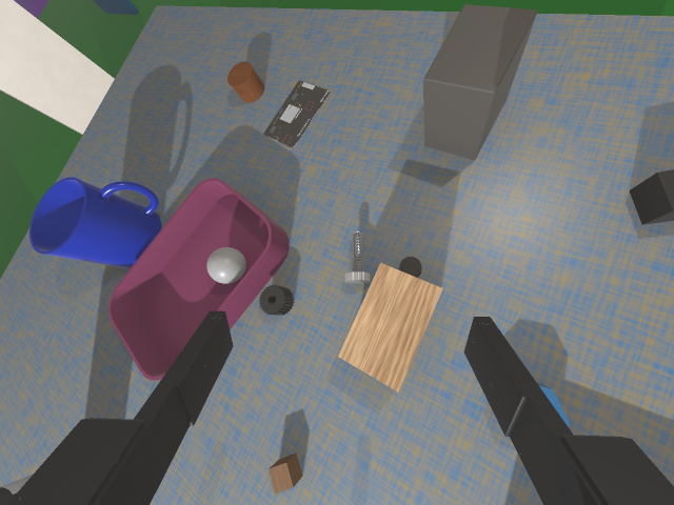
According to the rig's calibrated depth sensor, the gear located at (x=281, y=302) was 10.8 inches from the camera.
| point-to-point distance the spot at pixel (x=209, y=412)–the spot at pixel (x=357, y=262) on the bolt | 8.9 inches |
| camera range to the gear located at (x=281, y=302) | 10.8 inches |
